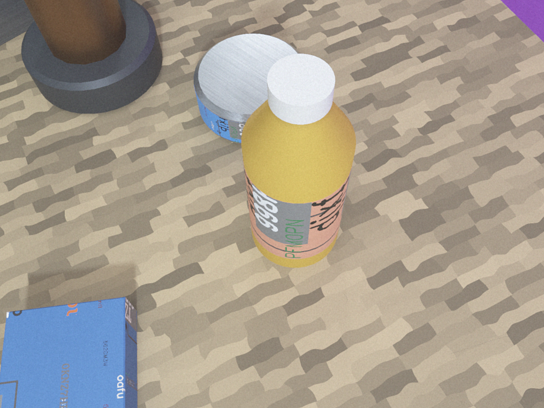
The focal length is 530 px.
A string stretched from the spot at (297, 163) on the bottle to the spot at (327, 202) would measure 4 cm.
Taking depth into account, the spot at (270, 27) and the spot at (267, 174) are 24 cm apart.
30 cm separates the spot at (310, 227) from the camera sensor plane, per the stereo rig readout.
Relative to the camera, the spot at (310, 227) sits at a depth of 30 cm.
